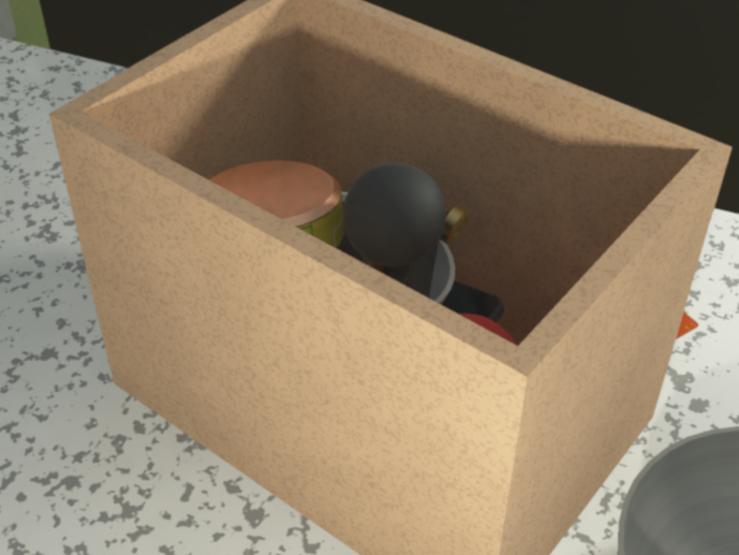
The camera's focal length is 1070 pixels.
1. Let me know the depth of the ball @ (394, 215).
Close to 0.56 m.
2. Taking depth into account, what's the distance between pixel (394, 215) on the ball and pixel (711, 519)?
Looks like 0.27 m.
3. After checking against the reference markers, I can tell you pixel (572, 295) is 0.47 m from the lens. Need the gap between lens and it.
0.47 m.
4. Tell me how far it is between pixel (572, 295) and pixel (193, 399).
Straight line: 0.28 m.
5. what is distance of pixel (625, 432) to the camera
0.65 m.
